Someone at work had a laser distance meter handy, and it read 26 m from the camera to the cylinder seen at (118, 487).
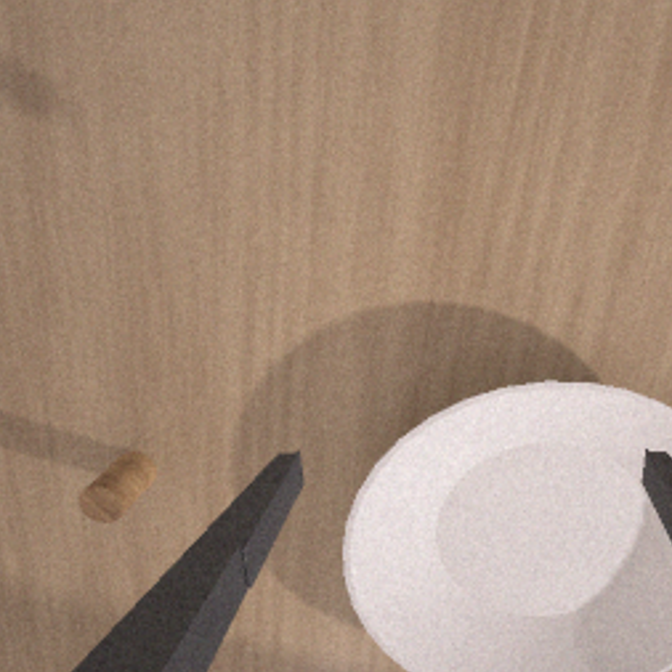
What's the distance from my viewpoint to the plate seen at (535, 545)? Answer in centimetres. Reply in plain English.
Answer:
Depth: 24.7 cm.
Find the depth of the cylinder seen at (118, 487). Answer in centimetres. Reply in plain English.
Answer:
It looks closer to 26 cm, so I'd double-check that 26 m.
